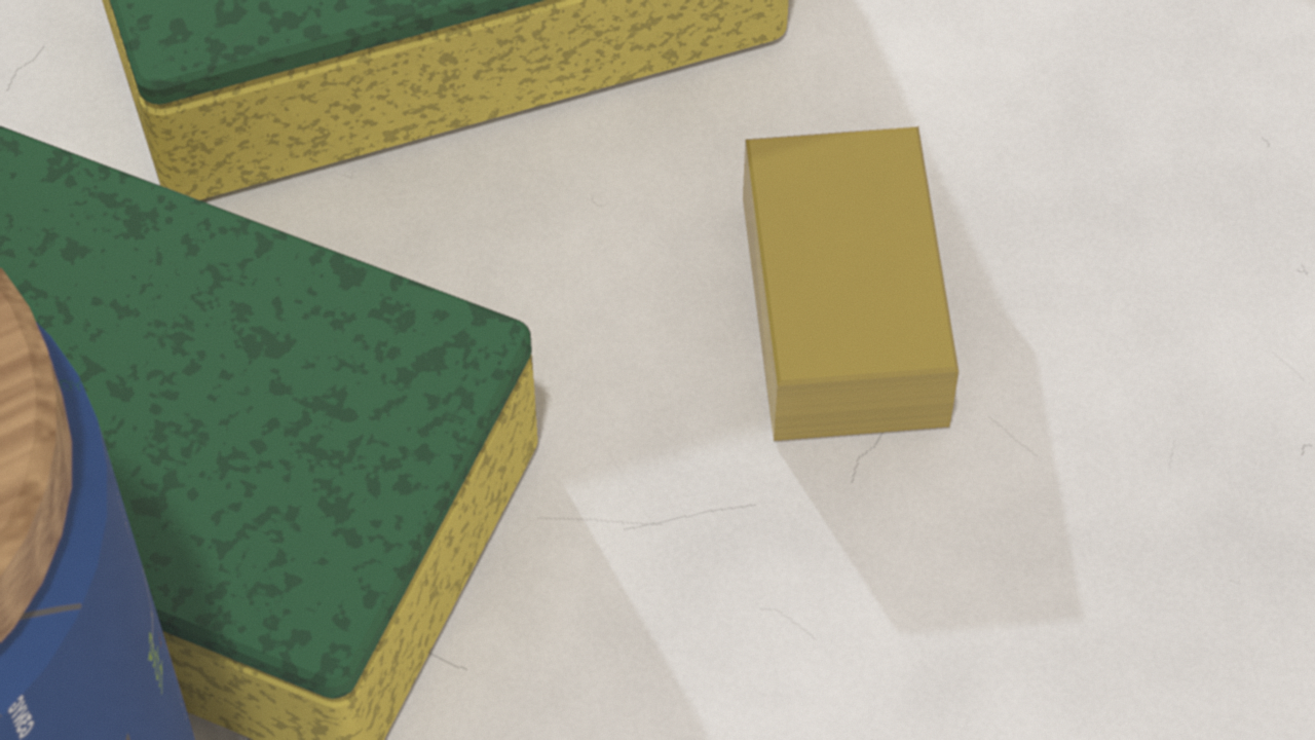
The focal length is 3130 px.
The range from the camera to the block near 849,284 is 50.6 centimeters.
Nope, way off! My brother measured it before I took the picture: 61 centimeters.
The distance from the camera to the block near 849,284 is 61 centimeters.
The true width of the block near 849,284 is 3.7 centimeters.
